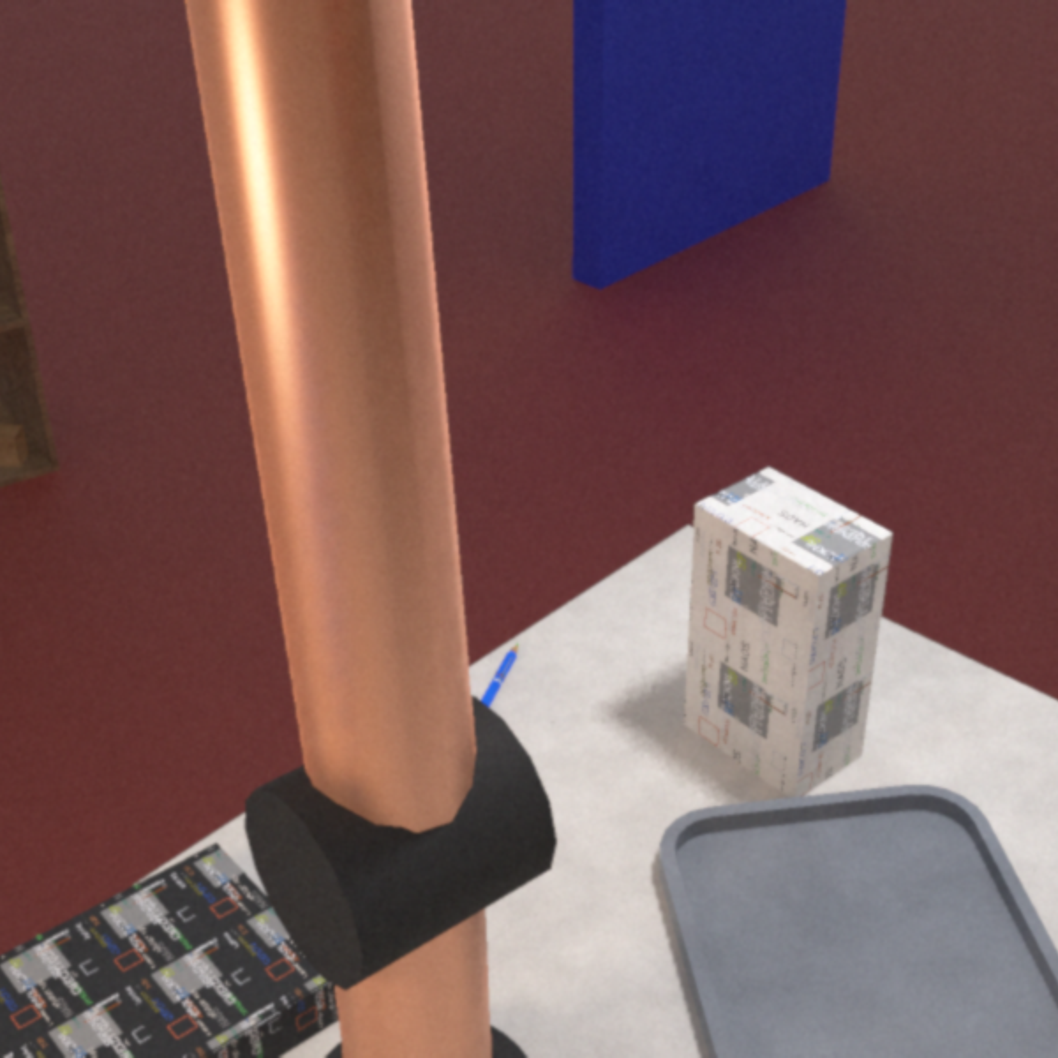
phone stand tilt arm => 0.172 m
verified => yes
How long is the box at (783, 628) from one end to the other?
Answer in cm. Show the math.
Distance ≈ 92.1 cm
Opposite edges: (759, 774), (798, 484)
Apparent size = √((798 − 759)² + (774 − 484)²) = 293 px
Focal length ≈ 1620 px
True size = distance × apparent size / focal length = 92.1 × 293 / 1620 = 16.7 cm
